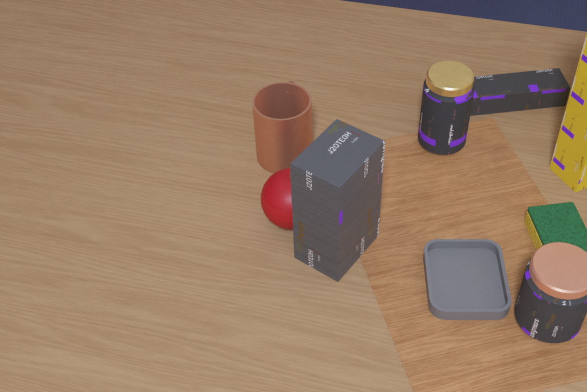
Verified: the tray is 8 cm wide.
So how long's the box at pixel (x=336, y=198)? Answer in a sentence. The overall length of the box at pixel (x=336, y=198) works out to 15.8 cm.
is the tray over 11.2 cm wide No.
